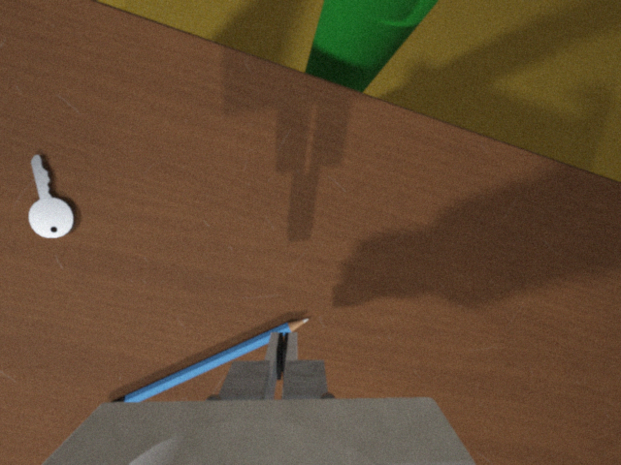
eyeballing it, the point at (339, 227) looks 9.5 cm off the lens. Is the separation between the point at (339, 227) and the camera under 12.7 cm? no
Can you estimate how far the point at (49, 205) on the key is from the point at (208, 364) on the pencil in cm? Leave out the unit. 12.7
